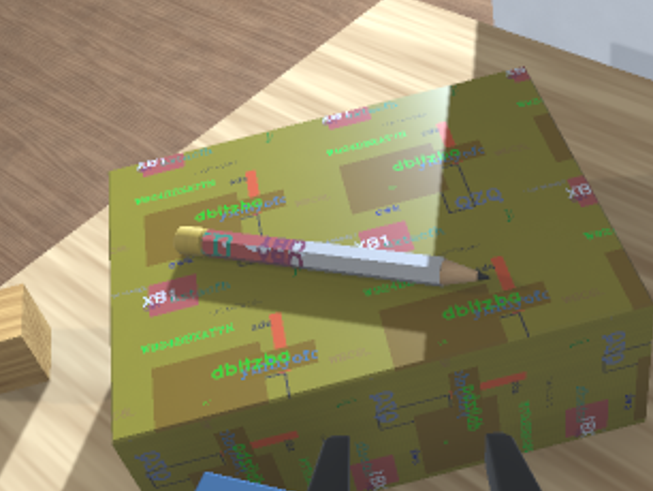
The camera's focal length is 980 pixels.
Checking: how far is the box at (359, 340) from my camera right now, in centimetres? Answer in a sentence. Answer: It's roughly 28.8cm from the lens.
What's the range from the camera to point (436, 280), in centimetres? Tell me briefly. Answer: 29.1cm.
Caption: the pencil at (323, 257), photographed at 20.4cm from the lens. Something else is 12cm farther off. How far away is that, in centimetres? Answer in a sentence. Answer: It works out to 32.4cm.
